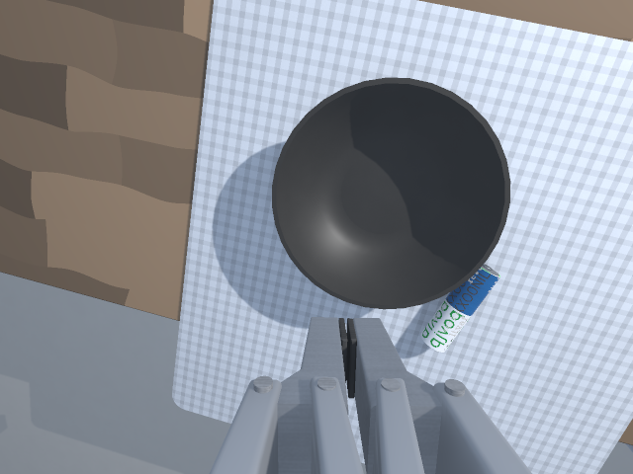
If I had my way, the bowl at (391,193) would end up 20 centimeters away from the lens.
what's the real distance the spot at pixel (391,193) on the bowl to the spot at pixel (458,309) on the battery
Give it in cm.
9.5 centimeters.
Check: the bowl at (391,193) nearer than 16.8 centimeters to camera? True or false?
False.
